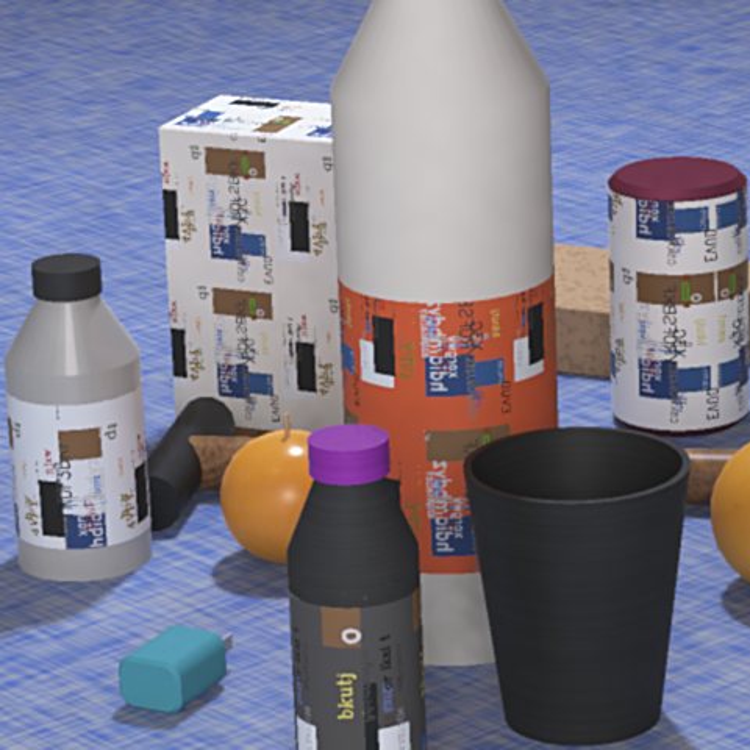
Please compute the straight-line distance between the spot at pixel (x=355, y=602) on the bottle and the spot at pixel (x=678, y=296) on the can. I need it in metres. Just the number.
0.44
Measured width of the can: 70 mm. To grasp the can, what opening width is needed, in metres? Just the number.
0.07
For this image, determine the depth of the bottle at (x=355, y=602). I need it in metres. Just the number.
1.53
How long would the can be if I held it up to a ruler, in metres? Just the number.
0.14
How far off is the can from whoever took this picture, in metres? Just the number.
1.96
